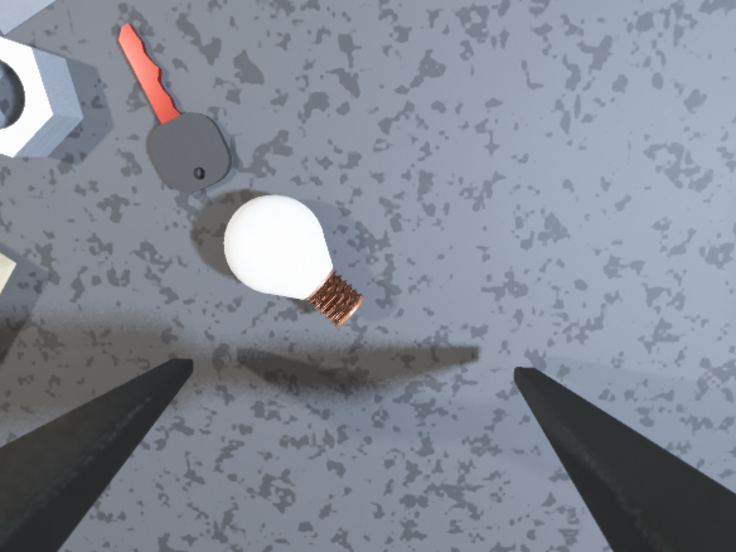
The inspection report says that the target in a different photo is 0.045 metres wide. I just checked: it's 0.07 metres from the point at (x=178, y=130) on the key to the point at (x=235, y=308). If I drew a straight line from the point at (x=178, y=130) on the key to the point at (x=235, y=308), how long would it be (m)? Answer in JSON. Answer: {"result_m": 0.07}
